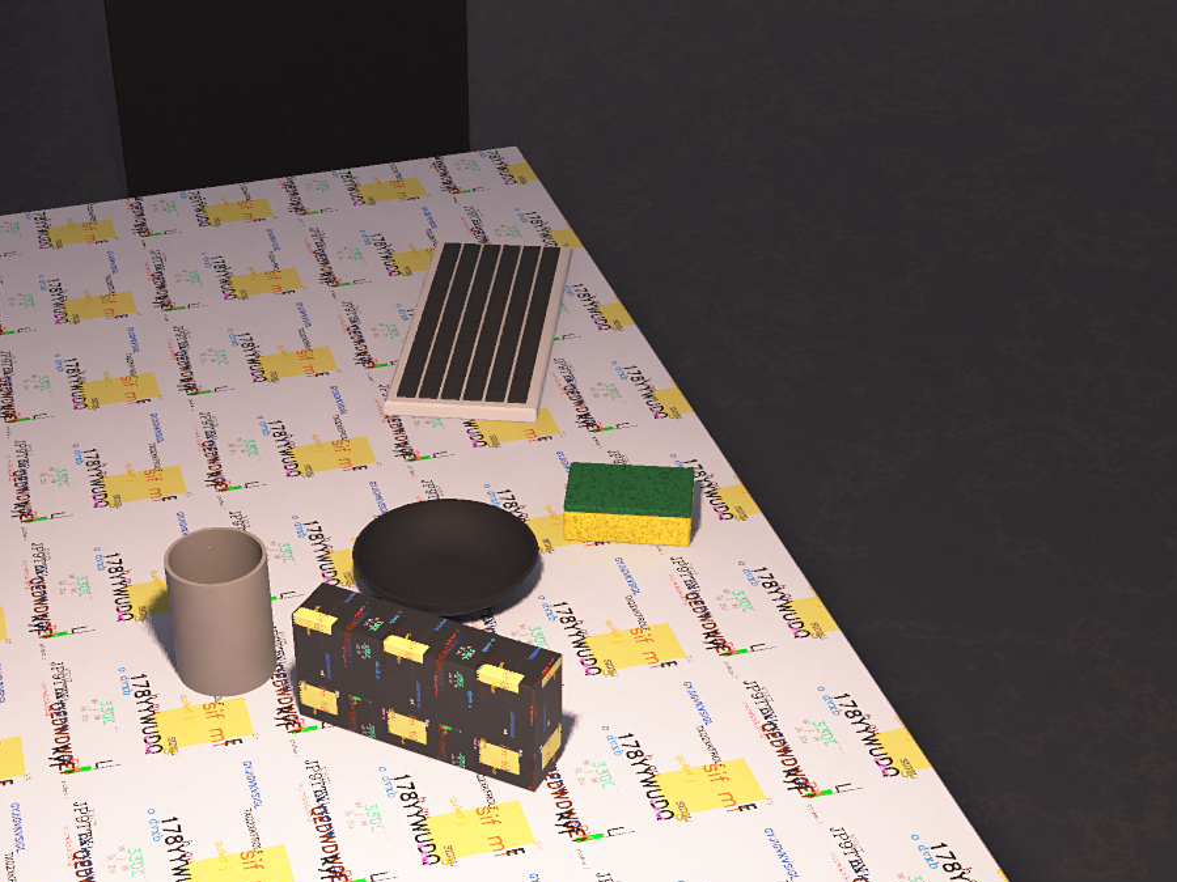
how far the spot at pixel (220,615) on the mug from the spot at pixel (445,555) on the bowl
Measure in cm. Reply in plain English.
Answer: About 23 cm.
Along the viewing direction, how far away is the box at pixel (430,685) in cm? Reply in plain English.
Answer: Roughly 141 cm from the viewpoint.
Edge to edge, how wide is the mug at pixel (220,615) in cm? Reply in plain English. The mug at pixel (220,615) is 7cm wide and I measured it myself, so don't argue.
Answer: No need to estimate: it's 7 cm.
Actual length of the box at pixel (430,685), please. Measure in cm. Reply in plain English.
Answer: It's 19 cm long.
